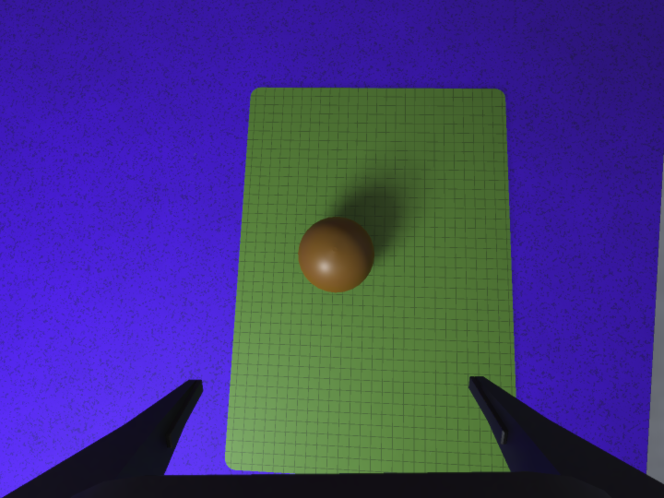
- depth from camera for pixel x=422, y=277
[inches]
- Approx. 13.3 inches.
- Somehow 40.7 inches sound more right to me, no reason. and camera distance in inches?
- Approx. 13.3 inches.
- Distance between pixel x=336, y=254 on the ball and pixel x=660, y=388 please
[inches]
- Approx. 58.6 inches.
